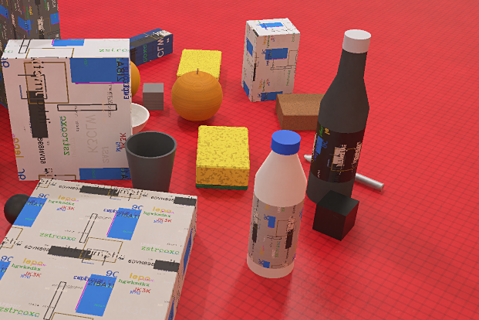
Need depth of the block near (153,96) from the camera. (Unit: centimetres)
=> 108.5
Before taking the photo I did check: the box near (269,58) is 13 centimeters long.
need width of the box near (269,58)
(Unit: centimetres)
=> 8.7
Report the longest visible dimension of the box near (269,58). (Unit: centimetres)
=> 13
